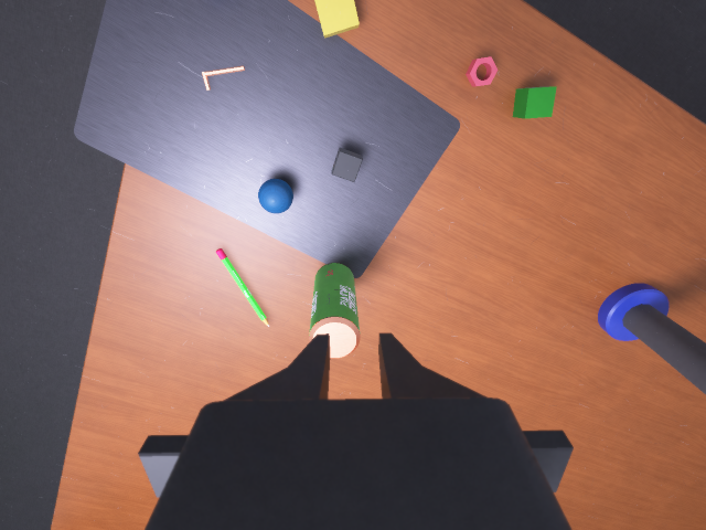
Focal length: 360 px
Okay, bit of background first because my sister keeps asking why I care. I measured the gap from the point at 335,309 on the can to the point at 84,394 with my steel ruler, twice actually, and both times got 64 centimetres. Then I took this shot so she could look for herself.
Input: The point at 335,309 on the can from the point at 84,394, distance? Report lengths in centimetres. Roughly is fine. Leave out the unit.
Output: 64
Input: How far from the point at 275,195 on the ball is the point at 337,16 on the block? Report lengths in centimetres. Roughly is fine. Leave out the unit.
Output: 25
